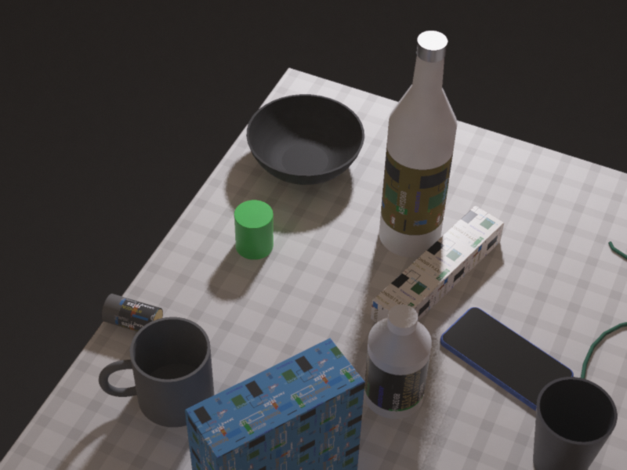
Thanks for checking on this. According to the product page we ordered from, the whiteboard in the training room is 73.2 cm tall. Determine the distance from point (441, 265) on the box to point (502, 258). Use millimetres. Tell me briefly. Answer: About 97 mm apart.
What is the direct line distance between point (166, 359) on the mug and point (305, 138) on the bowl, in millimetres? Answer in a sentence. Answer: That's roughly 394 mm.
